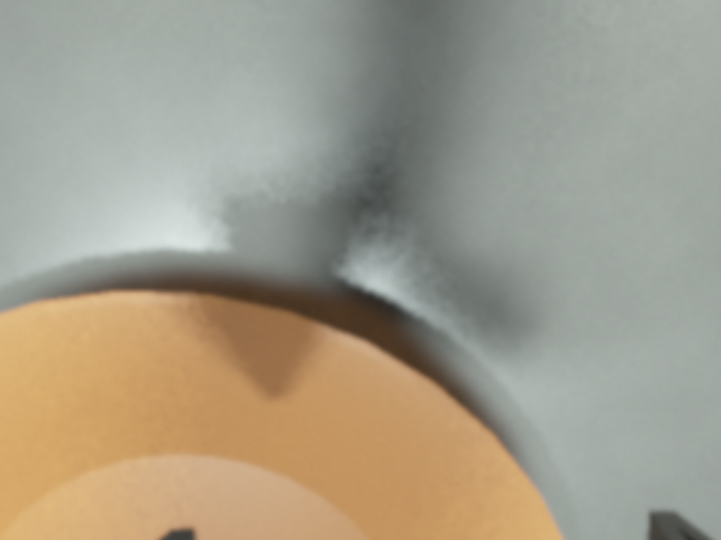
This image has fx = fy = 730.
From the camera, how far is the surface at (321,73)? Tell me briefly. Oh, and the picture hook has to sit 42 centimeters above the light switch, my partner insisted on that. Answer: The camera sees the surface at (321,73) at a depth of 17.5 centimeters.
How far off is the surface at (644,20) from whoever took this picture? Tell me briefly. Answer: Along the camera's viewing axis, the surface at (644,20) is 17.2 centimeters out.
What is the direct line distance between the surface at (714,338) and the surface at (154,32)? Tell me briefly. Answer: The 3D distance between the surface at (714,338) and the surface at (154,32) comes to 15.5 centimeters.
